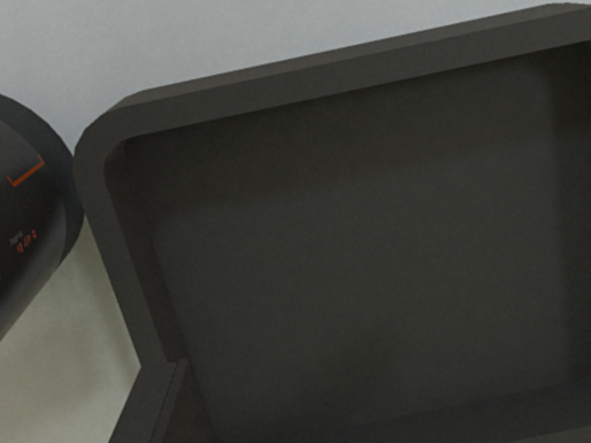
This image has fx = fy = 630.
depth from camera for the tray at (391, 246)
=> 6 in.
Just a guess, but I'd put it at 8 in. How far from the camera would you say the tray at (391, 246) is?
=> 6 in.
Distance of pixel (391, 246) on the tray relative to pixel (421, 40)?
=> 2 in.
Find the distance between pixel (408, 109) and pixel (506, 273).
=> 2 in.
